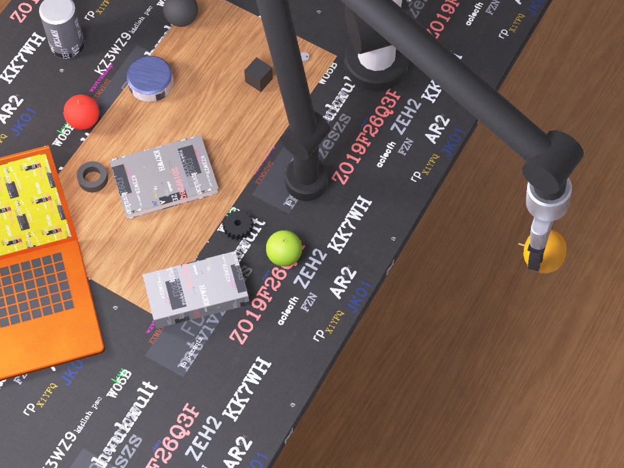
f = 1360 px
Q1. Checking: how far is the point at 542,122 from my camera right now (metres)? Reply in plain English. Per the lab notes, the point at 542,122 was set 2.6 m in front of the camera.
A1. The camera is separated from the point at 542,122 by 2.6 m.

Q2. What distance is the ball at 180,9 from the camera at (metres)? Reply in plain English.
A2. Seen from the camera, the ball at 180,9 lies at a depth of 1.9 m.

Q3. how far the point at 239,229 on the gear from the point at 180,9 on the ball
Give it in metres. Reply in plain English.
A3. In the real scene, the point at 239,229 on the gear and the point at 180,9 on the ball are separated by 0.3 m, point to point.

